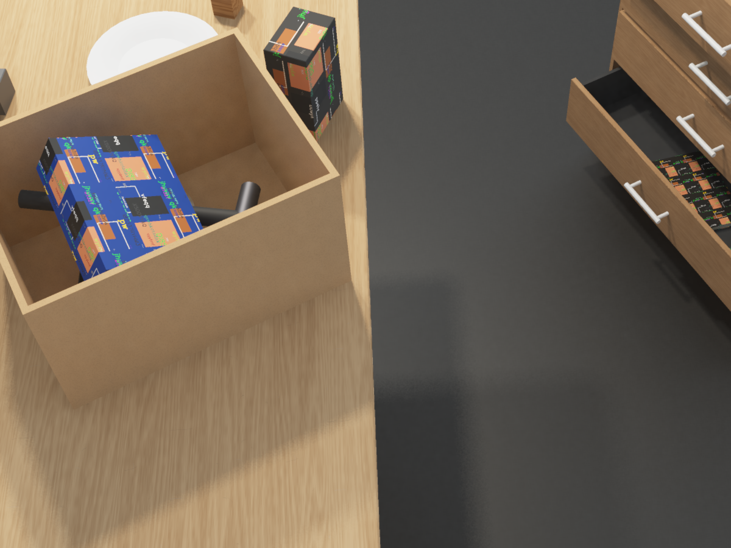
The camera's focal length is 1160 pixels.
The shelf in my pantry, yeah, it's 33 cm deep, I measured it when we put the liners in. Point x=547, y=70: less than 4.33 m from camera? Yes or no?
Yes
